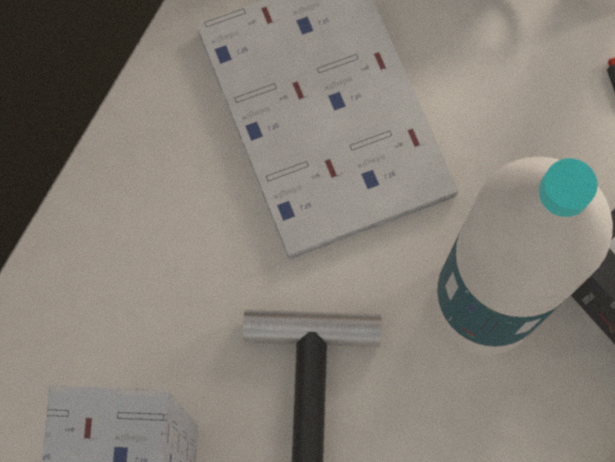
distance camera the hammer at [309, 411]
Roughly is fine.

87 centimetres.

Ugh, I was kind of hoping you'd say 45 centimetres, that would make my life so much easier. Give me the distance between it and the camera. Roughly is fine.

87 centimetres.

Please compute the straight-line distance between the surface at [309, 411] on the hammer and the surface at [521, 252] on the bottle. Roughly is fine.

27 centimetres.

